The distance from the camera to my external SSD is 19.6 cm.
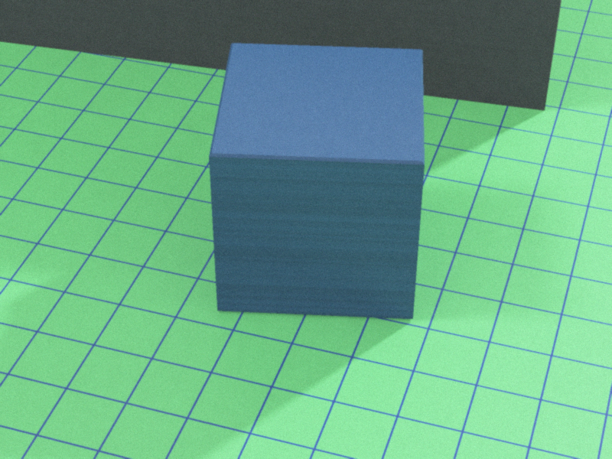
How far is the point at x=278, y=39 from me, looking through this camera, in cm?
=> 51.8
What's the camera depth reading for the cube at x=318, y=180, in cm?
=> 38.5
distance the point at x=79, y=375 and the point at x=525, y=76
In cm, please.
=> 21.2
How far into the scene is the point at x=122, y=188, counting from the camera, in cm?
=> 47.2
